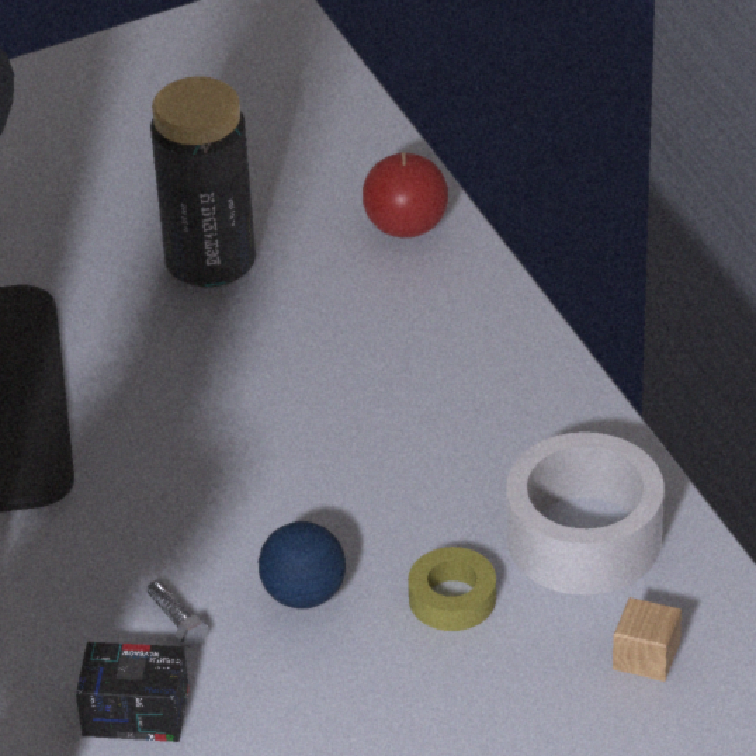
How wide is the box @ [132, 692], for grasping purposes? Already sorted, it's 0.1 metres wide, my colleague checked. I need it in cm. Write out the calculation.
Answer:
Physical size ≈ 10.0 cm, as given
So the width is 10.0 cm.
